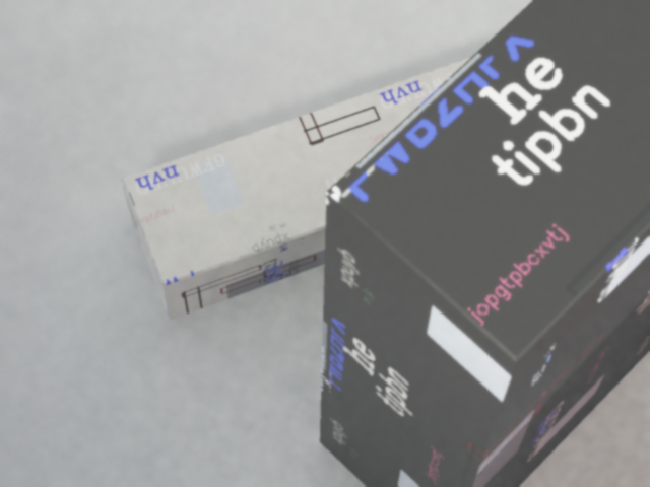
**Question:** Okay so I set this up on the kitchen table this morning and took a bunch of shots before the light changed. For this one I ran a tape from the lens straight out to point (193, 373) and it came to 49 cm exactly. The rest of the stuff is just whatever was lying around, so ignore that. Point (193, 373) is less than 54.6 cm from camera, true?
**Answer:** Yes.

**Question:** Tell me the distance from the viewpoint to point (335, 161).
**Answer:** 48.5 cm from the camera.

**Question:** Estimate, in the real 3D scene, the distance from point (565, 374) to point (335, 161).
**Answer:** It comes to 12.5 cm.

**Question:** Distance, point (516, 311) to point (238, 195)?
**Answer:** I get 17.6 cm.

